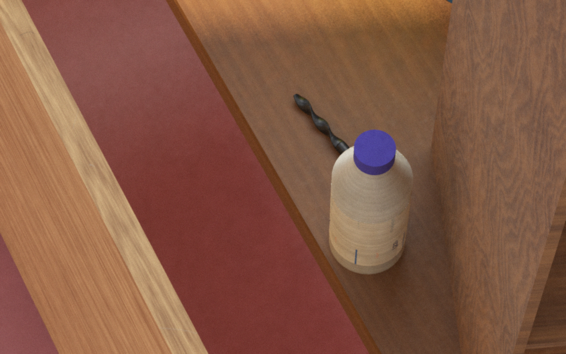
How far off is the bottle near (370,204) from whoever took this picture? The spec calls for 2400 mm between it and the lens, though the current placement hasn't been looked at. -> 1241 mm
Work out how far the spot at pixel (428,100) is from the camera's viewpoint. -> 1410 mm
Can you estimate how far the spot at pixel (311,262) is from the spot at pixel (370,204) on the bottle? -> 1110 mm
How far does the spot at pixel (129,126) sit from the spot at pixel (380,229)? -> 1220 mm
